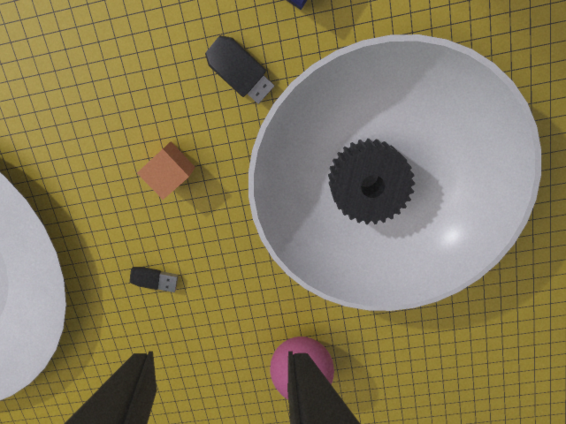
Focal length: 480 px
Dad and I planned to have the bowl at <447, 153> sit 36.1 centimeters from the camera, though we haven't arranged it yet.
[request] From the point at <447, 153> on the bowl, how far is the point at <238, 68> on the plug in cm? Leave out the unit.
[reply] 13.3
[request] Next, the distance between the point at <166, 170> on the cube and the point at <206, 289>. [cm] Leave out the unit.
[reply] 9.4
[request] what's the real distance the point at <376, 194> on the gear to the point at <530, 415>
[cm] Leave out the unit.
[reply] 21.8
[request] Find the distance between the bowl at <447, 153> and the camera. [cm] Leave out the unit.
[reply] 29.4
